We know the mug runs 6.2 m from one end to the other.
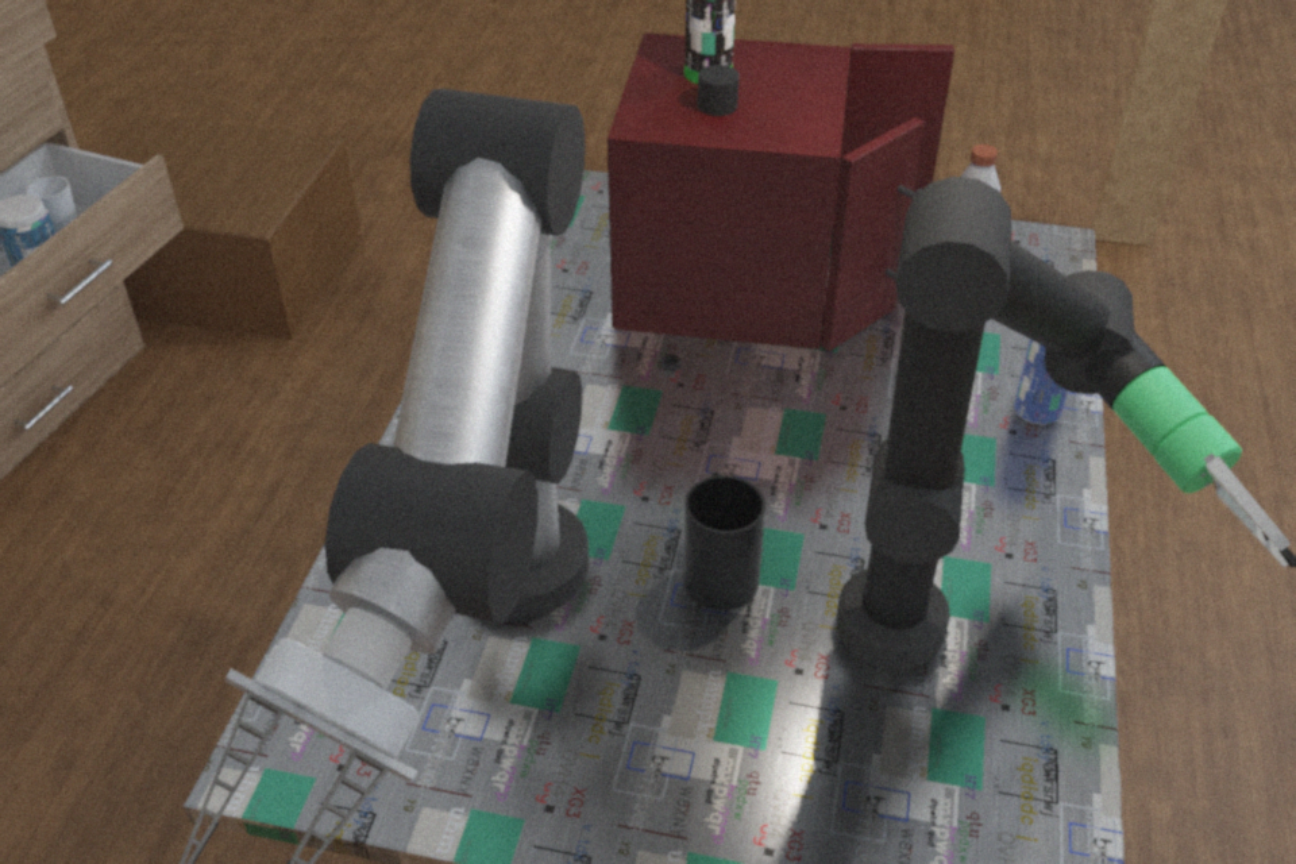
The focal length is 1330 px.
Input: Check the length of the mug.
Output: It looks closer to 0.13 m, so I'd double-check that 6.2 m.
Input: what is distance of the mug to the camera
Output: 1.22 m
